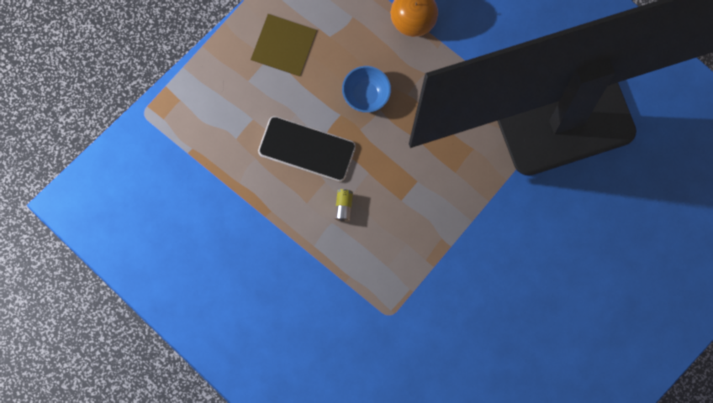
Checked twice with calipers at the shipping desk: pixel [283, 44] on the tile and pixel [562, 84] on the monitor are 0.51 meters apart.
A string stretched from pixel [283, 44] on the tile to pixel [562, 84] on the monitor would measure 0.51 meters.
